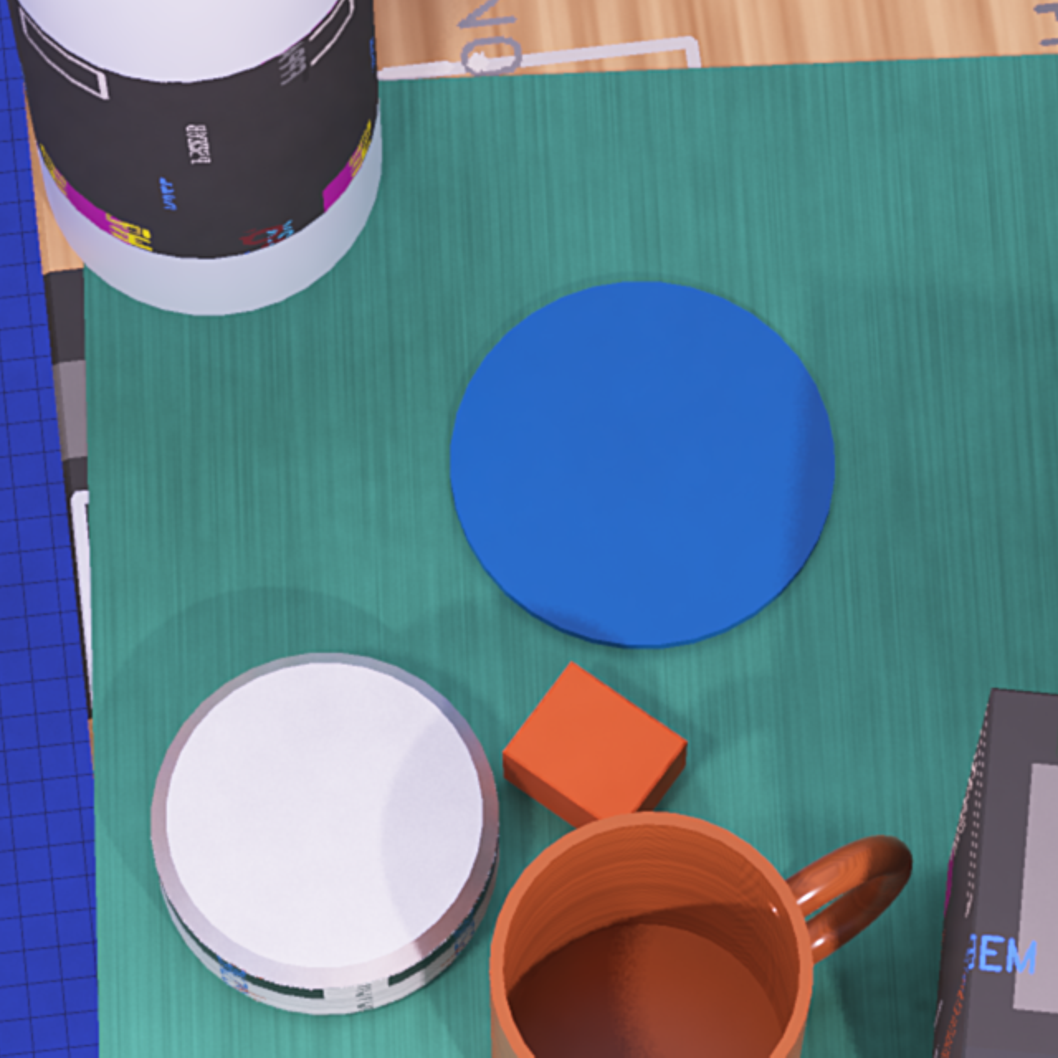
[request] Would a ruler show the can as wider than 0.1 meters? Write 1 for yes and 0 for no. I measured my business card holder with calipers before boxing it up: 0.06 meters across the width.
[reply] 0
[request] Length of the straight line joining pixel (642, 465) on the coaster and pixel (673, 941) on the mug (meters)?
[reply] 0.12 meters
